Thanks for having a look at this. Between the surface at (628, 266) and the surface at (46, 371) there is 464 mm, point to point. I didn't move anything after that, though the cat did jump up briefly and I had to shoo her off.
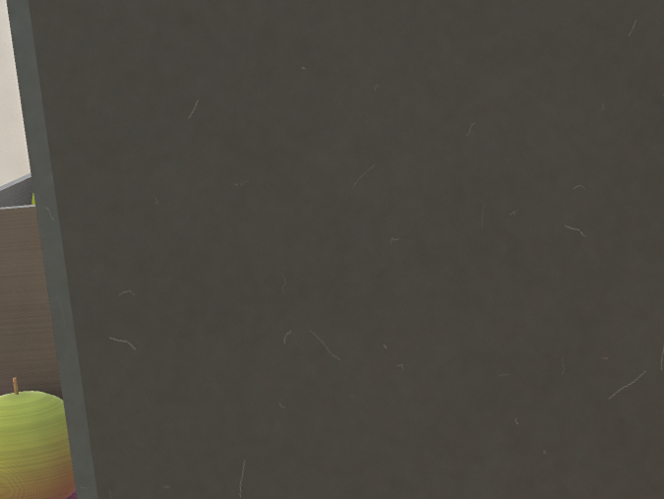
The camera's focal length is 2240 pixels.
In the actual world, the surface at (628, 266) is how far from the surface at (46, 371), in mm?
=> 464 mm
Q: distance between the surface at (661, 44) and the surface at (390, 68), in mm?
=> 176 mm
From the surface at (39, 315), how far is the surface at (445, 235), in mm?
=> 448 mm
